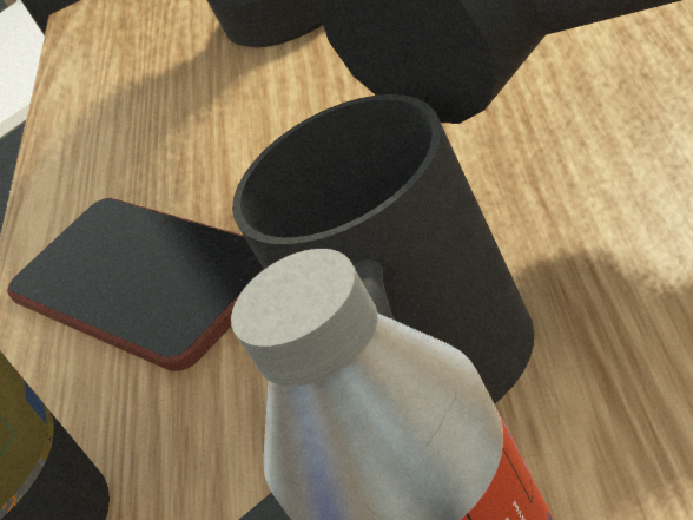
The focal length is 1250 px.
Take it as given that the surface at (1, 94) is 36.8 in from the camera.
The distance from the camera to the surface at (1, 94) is 36.8 in.
